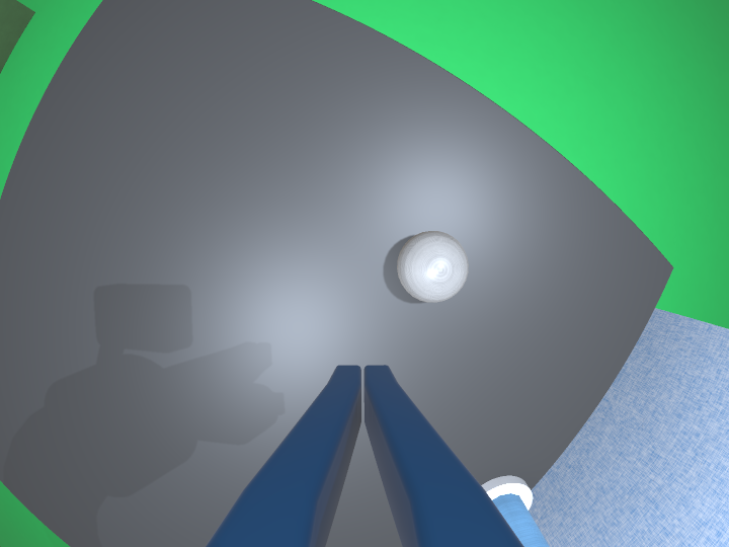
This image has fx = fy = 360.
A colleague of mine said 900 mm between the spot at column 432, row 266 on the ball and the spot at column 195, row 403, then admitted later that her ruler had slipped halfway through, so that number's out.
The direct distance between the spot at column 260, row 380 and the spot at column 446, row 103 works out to 360 mm.
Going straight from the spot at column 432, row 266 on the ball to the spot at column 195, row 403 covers 314 mm.
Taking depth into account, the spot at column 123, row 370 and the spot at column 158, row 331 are 85 mm apart.
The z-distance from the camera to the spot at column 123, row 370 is 375 mm.
